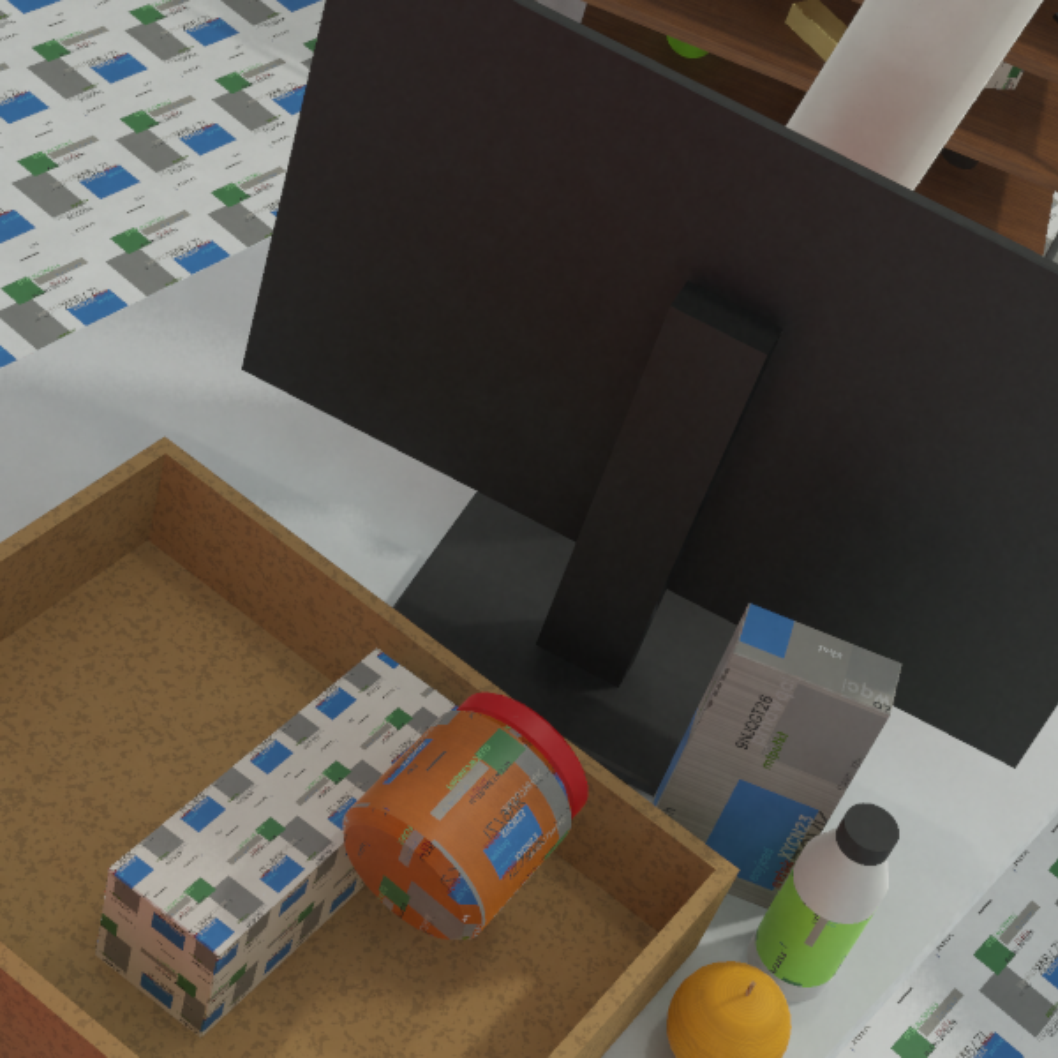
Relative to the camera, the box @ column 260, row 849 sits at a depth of 109 cm.
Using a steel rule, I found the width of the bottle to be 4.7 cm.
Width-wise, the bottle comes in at 4.7 cm.
